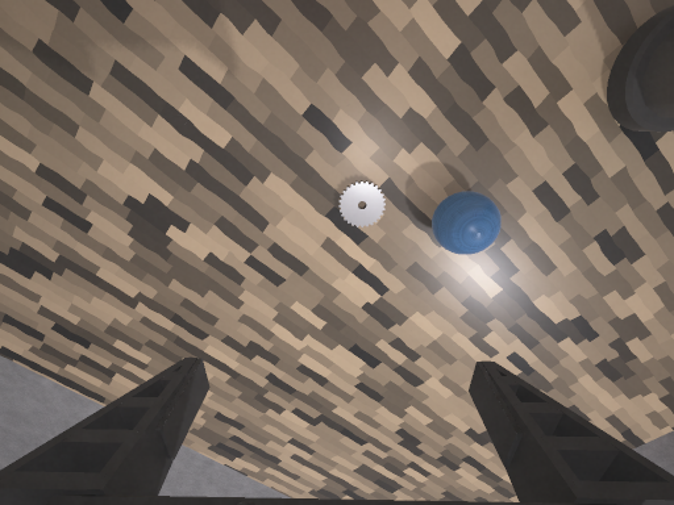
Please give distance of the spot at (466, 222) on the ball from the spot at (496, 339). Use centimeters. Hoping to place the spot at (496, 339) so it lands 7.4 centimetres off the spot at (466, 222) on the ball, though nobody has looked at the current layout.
19.6 centimetres.

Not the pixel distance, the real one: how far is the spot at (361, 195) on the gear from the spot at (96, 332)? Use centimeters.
36 centimetres.

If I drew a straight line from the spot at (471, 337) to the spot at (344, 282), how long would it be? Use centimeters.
17.3 centimetres.

